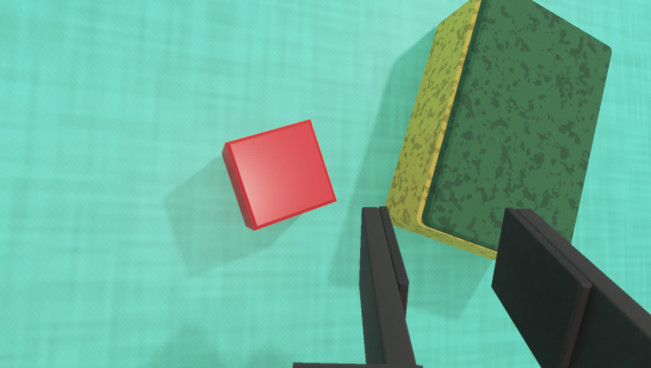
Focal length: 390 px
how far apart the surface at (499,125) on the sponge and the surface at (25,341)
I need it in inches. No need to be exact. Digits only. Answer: 7
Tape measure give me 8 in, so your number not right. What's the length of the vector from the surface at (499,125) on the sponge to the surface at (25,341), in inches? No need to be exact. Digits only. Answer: 8
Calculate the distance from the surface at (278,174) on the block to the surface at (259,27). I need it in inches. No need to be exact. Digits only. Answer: 3
